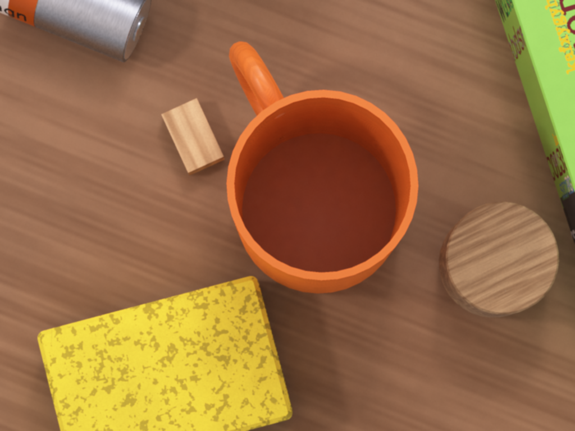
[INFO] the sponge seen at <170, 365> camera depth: 29.2 in.
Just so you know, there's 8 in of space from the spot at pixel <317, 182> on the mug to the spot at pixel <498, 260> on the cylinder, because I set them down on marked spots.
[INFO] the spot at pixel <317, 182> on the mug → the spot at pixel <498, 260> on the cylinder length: 8 in.
